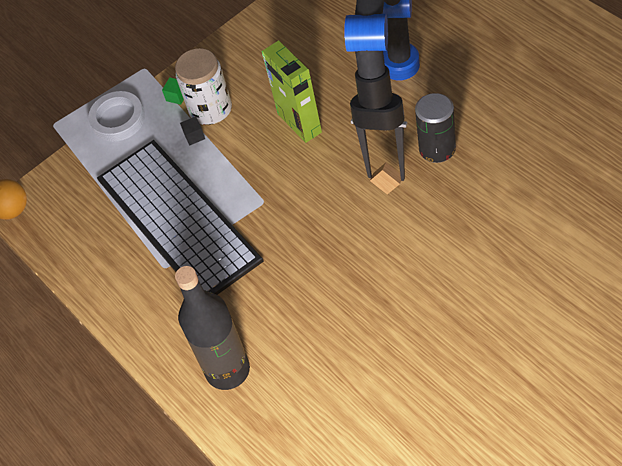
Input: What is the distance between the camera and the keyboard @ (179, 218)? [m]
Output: about 2.02 m
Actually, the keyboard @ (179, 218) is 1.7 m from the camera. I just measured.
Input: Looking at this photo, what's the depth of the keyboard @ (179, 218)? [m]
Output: 1.7 m
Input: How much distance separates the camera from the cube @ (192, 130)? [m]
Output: about 1.77 m
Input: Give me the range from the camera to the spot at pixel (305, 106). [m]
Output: about 1.7 m
